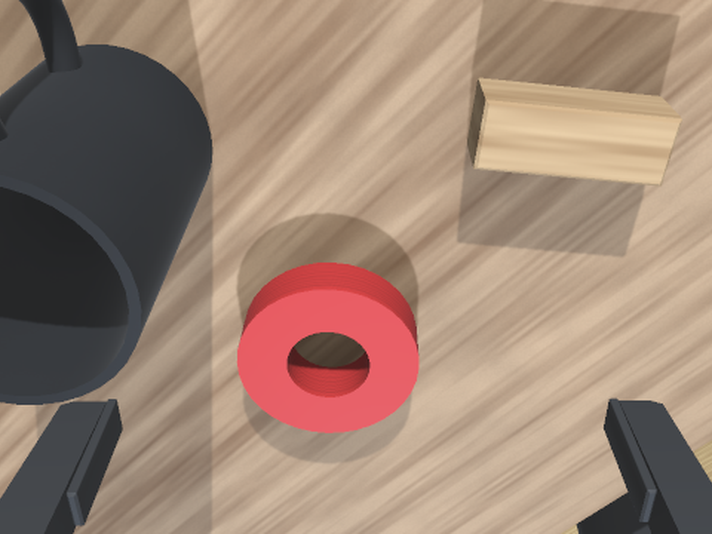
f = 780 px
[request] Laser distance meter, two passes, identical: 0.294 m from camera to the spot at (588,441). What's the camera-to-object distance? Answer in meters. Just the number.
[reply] 0.294
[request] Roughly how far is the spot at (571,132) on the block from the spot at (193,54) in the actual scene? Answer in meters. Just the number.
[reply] 0.107
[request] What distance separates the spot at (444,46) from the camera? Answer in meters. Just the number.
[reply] 0.217
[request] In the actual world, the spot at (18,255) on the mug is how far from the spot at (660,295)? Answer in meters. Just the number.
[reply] 0.199
